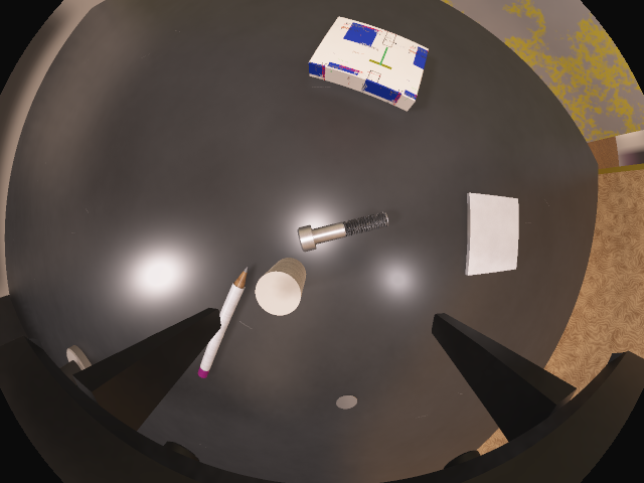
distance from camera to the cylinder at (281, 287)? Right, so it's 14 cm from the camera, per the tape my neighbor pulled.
14 cm.
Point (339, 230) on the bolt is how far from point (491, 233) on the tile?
Approximately 17.2 cm.
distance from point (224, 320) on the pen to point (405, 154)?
Approximately 23.6 cm.
